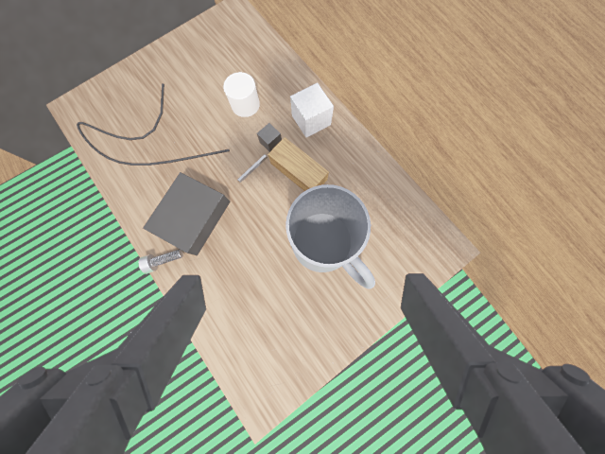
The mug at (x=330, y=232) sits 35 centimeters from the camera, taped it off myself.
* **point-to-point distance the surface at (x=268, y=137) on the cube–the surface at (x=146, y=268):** 23 centimeters
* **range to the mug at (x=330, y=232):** 35 centimeters
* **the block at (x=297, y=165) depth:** 35 centimeters
